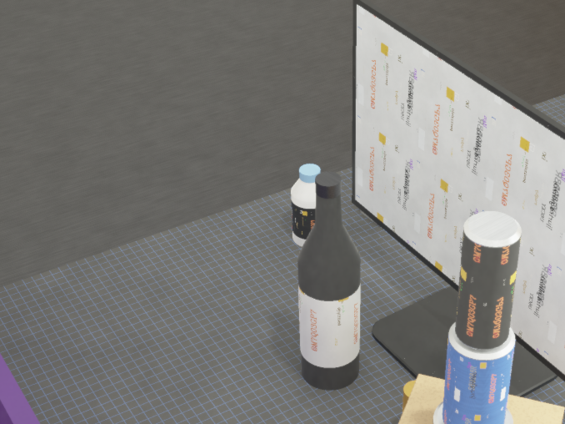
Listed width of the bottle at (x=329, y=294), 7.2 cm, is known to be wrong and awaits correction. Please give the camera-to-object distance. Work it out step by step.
Actual span ~ 7.3 cm
Endpoints: (298, 280), (359, 280)
Span in pixels = 359 - 298 = 61 px
Focal length ~ 1130 px
Distance = focal length * actual span / span in pixels = 1130 * 7.3 / 61 = 135.2 cm
